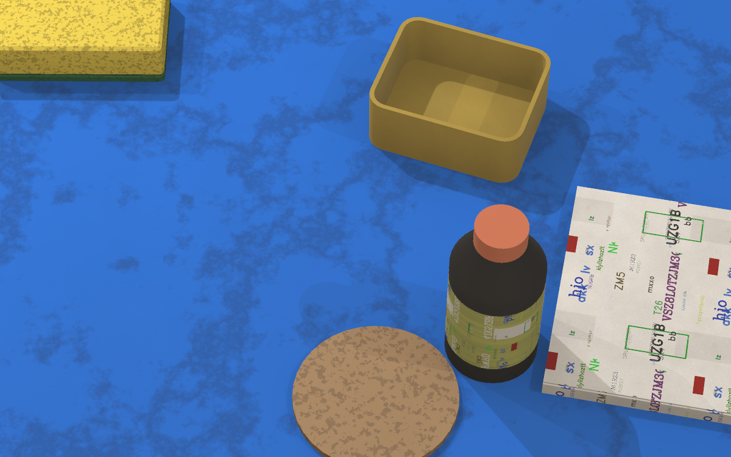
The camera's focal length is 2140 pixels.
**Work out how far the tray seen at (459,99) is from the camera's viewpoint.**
1359 millimeters

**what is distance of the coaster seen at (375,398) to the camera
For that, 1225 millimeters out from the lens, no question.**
1225 millimeters

